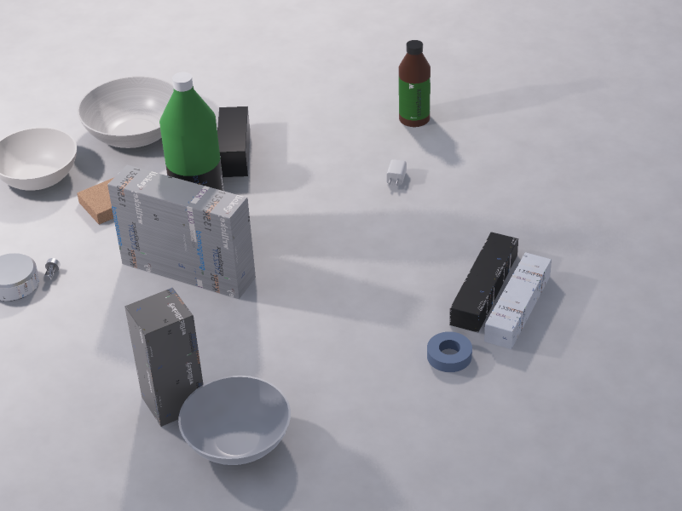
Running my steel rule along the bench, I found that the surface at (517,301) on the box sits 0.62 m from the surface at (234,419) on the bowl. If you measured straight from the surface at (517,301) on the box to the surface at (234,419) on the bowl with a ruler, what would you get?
0.62 m.

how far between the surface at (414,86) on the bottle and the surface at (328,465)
1.09 m.

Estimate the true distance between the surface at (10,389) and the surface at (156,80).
0.99 m.

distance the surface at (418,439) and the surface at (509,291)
0.4 m.

